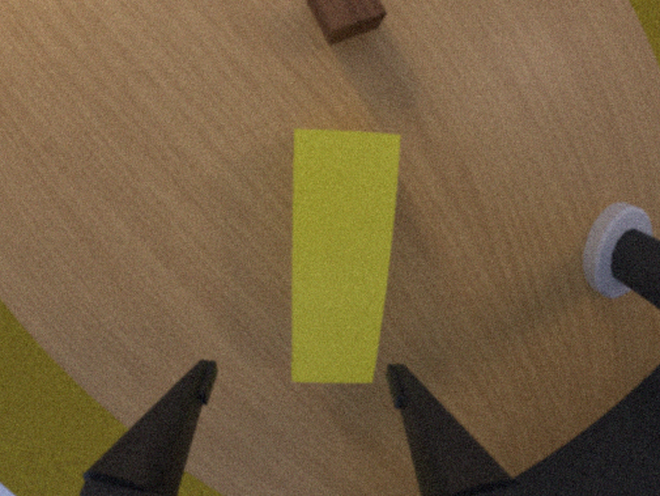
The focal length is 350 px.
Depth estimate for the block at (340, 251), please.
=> 17.7 cm
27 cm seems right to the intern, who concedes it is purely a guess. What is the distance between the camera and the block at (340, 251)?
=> 17.7 cm
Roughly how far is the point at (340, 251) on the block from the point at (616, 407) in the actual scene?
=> 47.8 cm
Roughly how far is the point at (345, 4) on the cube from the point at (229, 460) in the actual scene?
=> 41.9 cm
